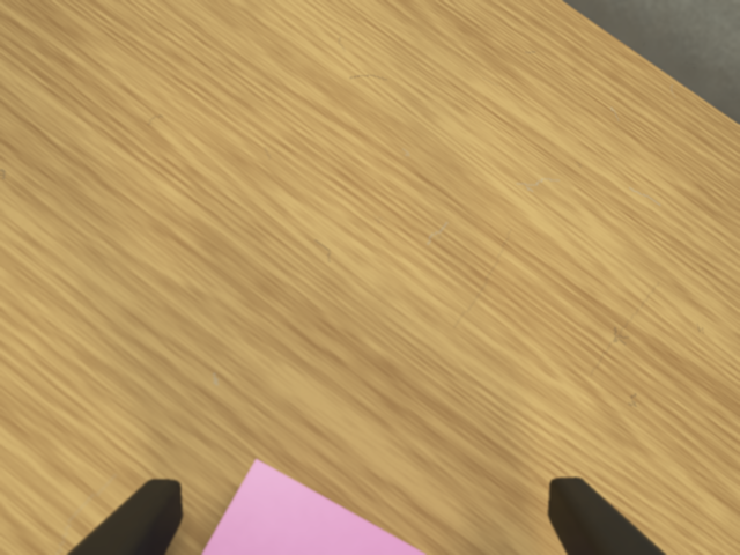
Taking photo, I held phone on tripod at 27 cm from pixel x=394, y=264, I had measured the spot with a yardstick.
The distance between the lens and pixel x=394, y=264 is 27 cm.
